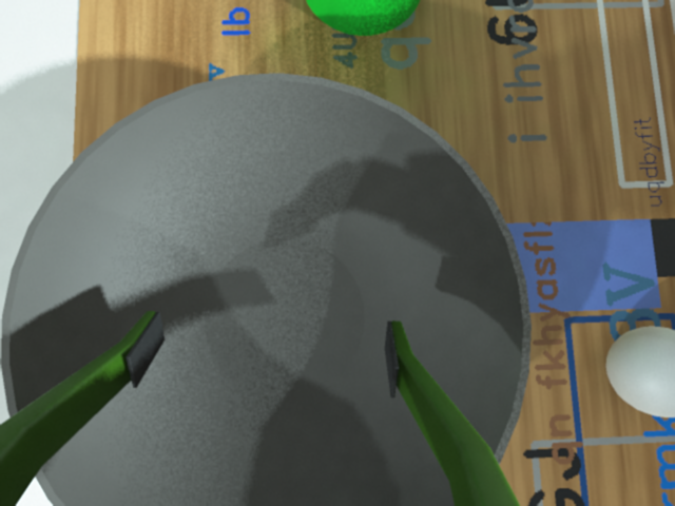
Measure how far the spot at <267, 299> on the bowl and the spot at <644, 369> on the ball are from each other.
170 mm
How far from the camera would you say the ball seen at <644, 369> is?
184 mm
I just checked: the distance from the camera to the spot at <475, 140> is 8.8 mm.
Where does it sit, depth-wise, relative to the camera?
That 8.8 mm doesn't fit this picture. I'd estimate 229 mm.
